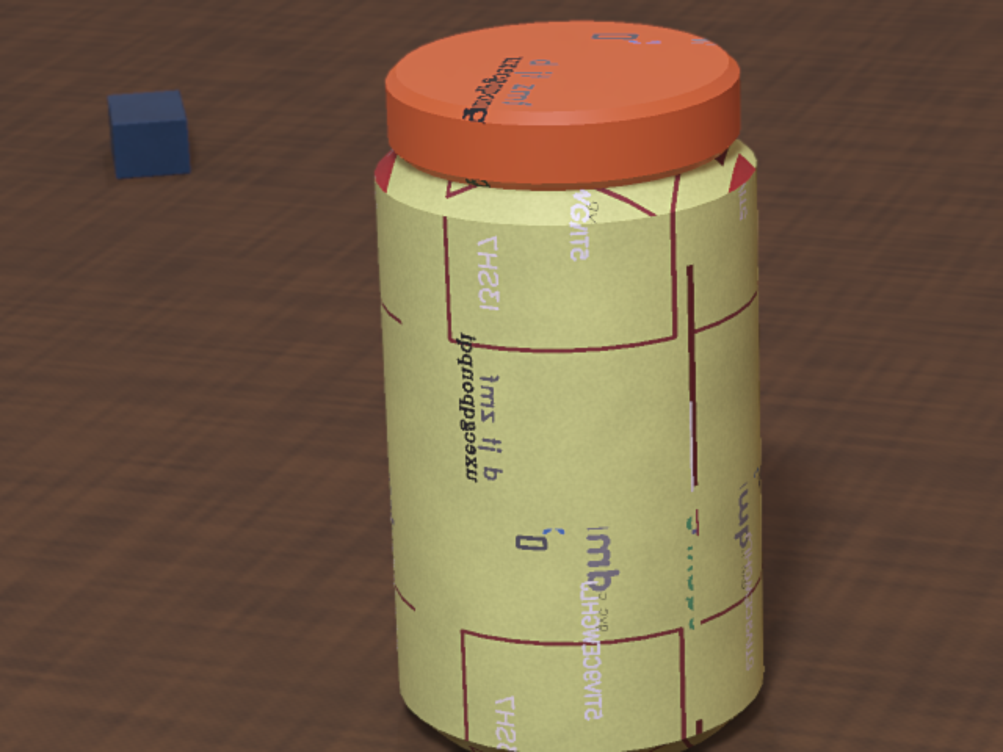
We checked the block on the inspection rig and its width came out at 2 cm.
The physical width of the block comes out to 2 cm.
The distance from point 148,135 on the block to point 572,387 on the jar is 39 cm.
